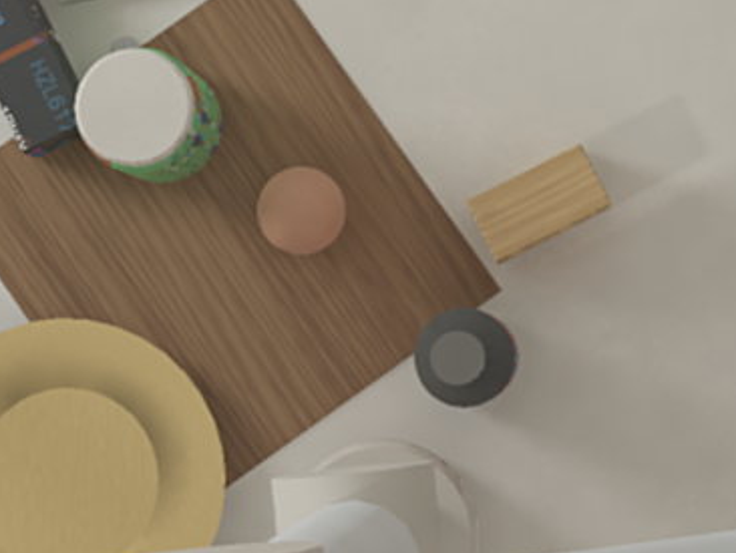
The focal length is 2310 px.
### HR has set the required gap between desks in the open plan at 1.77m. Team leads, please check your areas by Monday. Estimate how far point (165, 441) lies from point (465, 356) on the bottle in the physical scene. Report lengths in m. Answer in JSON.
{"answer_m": 0.31}

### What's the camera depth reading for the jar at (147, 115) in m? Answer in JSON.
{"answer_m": 1.43}

